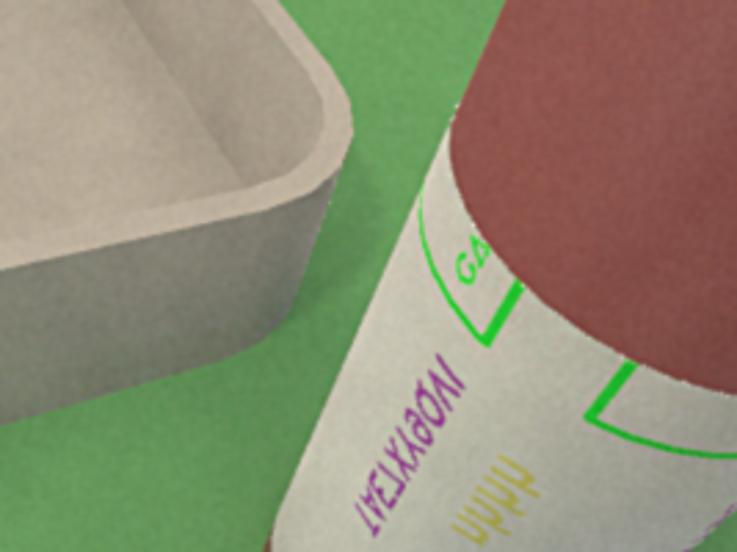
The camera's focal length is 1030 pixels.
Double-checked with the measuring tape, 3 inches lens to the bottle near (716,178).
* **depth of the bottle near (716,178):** 3 inches
